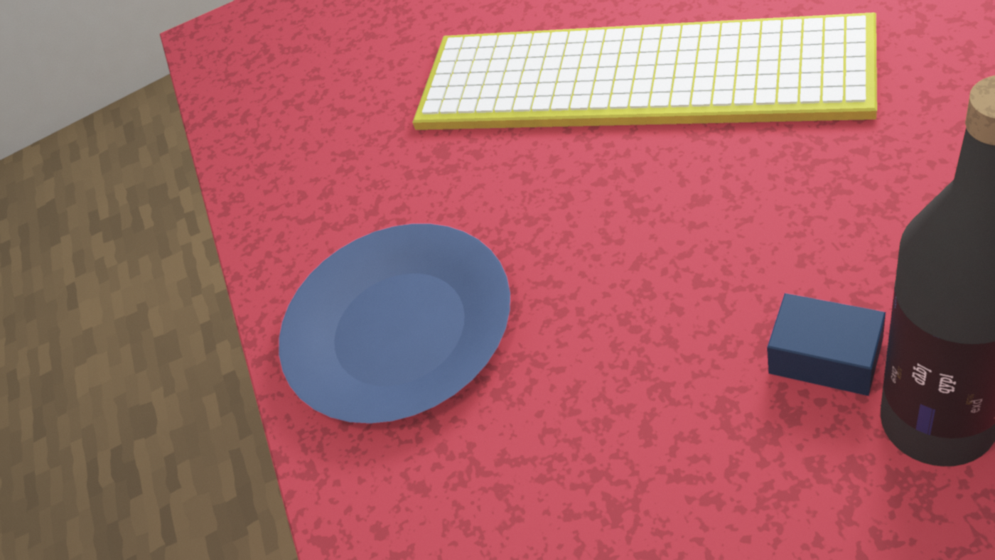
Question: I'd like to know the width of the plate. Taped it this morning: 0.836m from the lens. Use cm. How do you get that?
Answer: Distance from the camera = 83.6 cm (given)
Opposite edges: (286, 377), (503, 268)
Size in pixels = √((503 - 286)² + (377 - 268)²) = 243 px
Focal length ≈ 1000 px
Physical size = distance from the camera · size in pixels / focal length = 83.6 · 243 / 1000 = 20.3 cm
